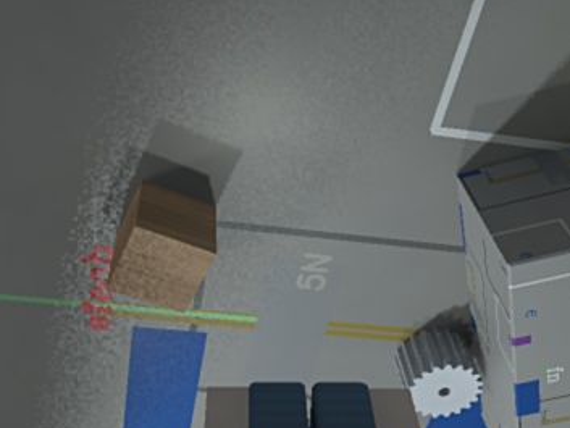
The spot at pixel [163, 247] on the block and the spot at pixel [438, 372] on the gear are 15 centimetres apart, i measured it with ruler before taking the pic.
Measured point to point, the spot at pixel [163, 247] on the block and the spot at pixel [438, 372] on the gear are 15 centimetres apart.
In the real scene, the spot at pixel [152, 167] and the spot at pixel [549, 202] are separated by 15.7 centimetres, point to point.
